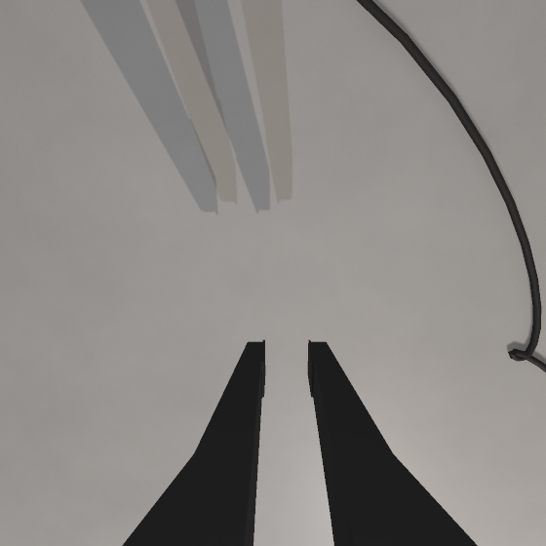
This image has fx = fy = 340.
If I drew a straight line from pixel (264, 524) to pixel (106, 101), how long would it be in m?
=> 0.261
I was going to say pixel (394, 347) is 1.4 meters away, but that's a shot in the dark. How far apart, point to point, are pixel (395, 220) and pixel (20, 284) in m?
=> 0.19
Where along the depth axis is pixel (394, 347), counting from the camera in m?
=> 0.184
